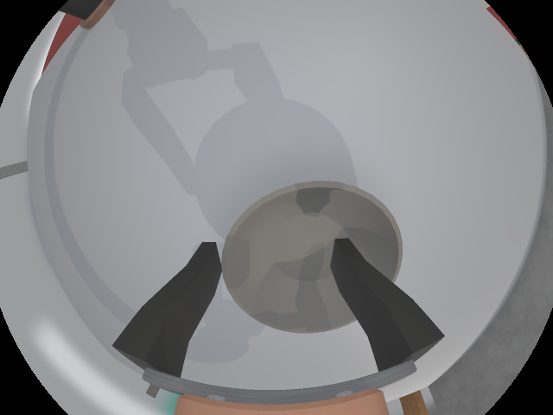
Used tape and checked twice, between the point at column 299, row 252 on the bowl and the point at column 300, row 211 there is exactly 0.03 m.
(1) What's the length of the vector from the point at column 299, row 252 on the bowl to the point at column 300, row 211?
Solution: 0.03 m.
